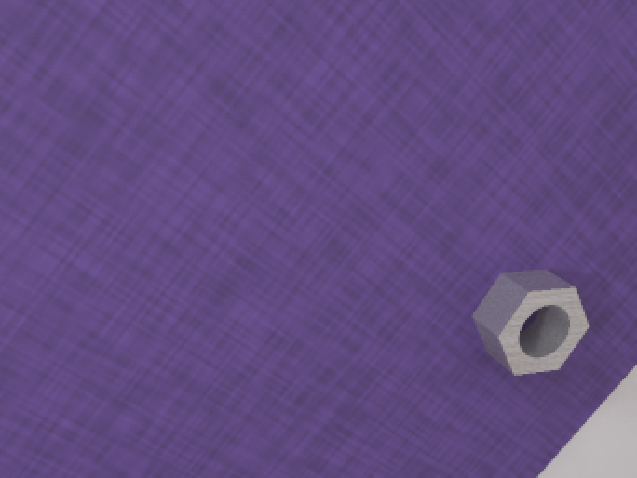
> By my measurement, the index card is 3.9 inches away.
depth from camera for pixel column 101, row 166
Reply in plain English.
Roughly 7 inches.
